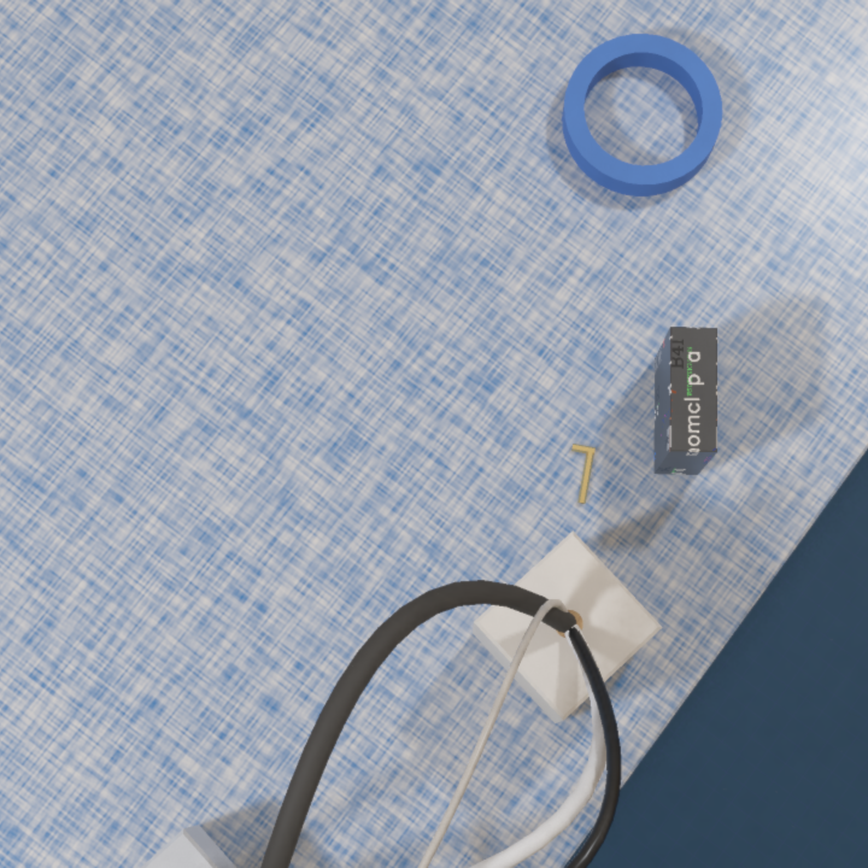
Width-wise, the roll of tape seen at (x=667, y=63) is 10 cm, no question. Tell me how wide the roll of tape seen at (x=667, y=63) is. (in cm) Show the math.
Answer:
True span ≈ 10.0 cm (from the question)
There's nothing to calculate: the width is 10.0 cm.
